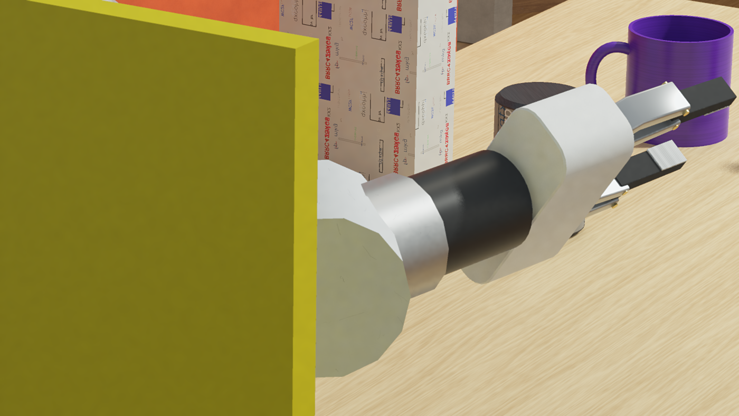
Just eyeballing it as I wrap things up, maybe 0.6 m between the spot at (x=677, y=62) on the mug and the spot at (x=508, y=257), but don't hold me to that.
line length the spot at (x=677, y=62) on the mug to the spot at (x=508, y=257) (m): 0.7
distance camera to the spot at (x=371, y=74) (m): 2.3
